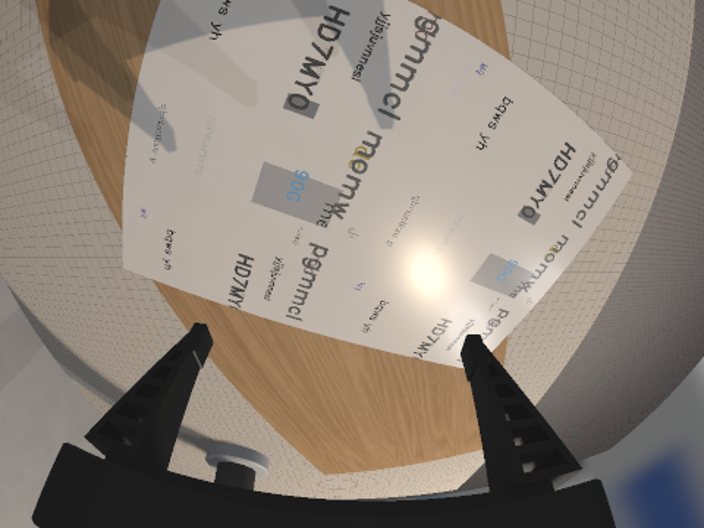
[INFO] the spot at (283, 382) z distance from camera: 268 mm
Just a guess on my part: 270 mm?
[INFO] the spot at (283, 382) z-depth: 268 mm
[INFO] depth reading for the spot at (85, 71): 116 mm
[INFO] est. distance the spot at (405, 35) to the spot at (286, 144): 79 mm
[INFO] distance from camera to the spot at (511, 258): 196 mm
